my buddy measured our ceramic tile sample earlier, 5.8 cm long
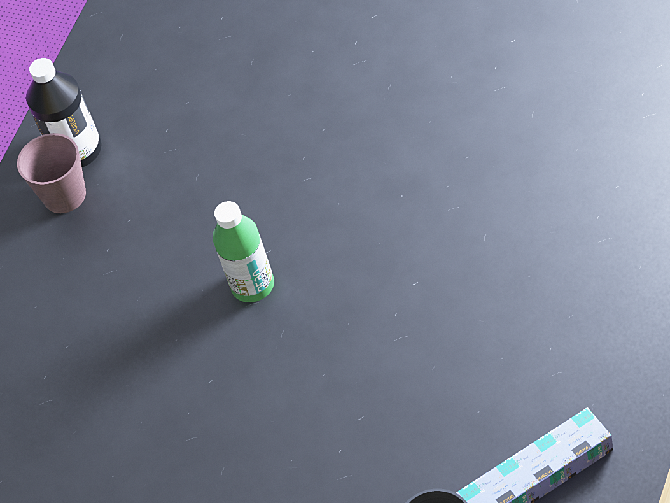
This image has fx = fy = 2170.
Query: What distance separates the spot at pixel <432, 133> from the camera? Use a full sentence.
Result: The spot at pixel <432, 133> sits 278 cm from the camera.
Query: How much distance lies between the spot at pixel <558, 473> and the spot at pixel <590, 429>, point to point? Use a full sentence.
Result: Between the spot at pixel <558, 473> and the spot at pixel <590, 429>, the distance is 6 cm.
